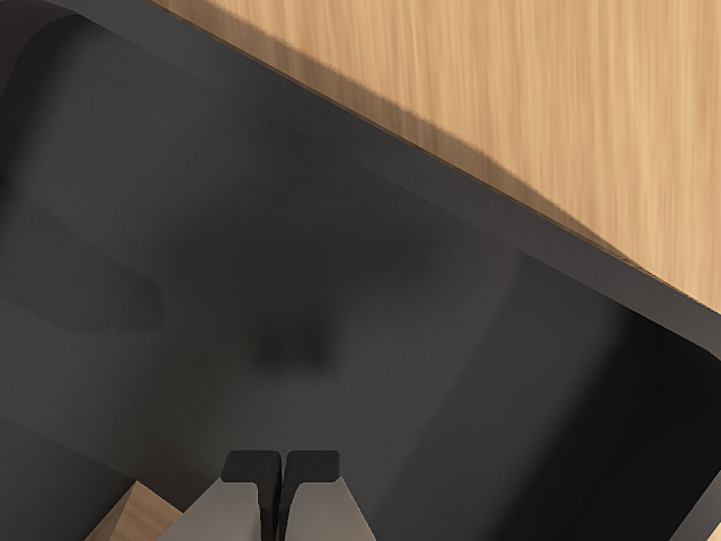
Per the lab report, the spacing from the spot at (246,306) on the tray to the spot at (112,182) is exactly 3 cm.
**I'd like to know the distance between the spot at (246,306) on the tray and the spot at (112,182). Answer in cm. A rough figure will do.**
3 cm

